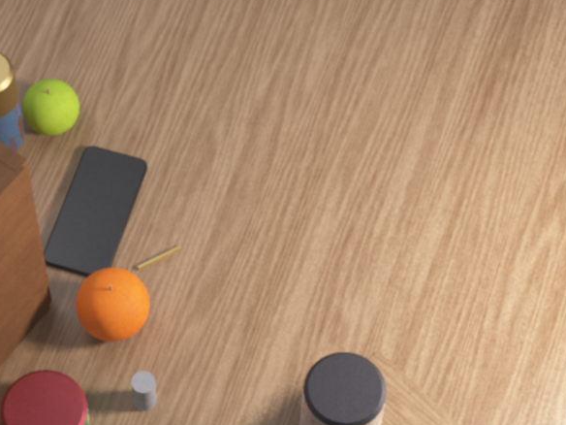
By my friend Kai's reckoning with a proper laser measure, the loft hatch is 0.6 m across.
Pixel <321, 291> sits 2 m from the camera.
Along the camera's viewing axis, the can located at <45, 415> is 1.9 m out.
